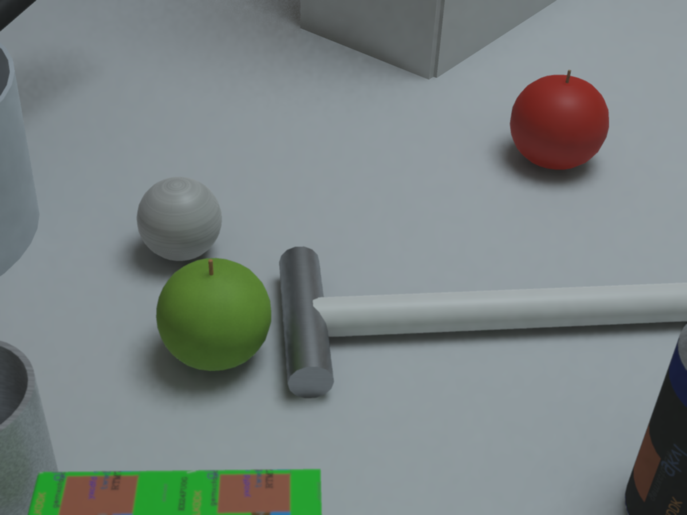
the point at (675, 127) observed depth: 82 centimetres.
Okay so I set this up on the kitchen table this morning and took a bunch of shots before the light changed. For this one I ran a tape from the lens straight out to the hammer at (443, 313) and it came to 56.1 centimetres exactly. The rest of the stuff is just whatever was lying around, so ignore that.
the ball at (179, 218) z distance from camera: 58.5 centimetres.
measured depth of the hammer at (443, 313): 56.1 centimetres.
